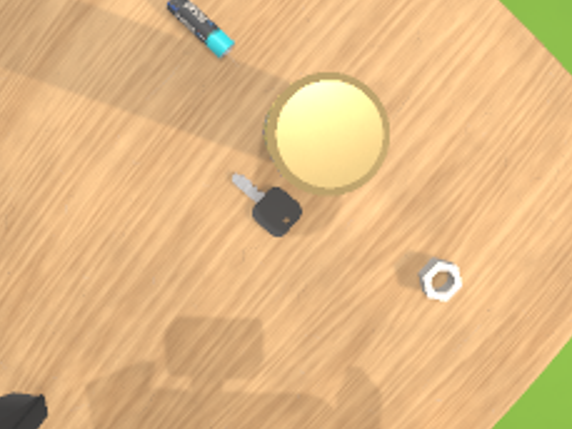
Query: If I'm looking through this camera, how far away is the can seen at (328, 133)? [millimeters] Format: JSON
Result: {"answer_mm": 229}
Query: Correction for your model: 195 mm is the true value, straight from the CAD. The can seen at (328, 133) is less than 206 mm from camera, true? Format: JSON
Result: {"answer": true}
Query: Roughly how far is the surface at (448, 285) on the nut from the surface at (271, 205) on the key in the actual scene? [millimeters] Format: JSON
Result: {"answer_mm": 115}
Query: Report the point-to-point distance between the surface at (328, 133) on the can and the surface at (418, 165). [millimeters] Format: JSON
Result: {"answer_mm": 134}
